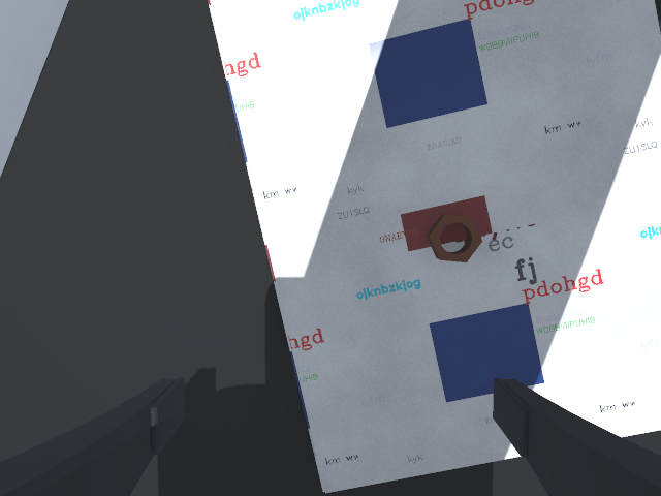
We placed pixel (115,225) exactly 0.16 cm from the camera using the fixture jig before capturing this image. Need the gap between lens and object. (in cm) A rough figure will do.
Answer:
0.16 cm can't be right. It looks like about 19 cm.
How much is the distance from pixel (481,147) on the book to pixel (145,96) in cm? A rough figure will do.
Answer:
About 13 cm.
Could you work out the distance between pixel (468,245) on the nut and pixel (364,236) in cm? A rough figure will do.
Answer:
About 4 cm.
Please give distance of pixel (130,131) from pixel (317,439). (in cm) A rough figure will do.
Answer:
About 14 cm.
